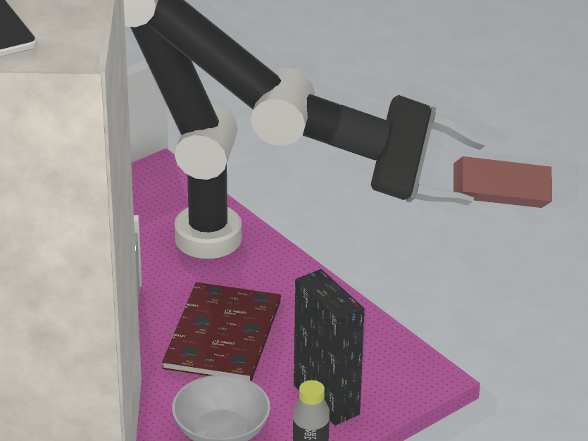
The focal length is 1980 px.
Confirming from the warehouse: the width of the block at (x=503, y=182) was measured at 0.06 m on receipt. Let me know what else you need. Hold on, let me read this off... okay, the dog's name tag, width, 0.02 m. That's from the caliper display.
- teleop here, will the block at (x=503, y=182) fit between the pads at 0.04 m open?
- No.
